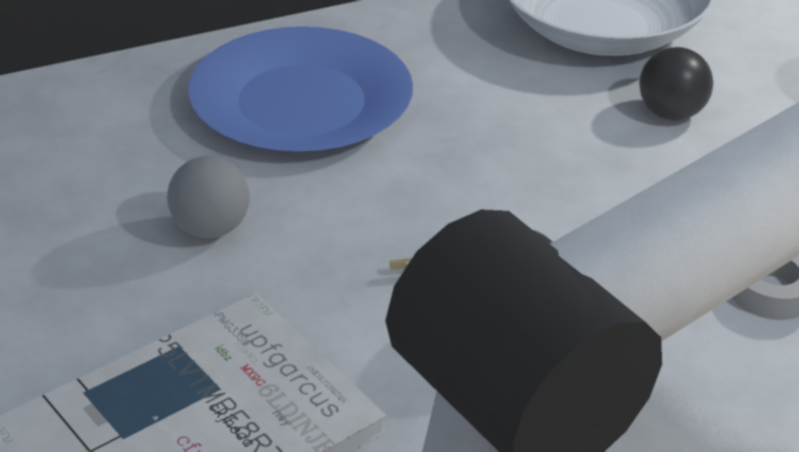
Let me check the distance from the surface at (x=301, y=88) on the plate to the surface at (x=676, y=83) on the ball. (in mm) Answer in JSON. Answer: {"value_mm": 292}
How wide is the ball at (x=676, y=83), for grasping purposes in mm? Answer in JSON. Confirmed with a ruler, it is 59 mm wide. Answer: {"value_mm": 59}
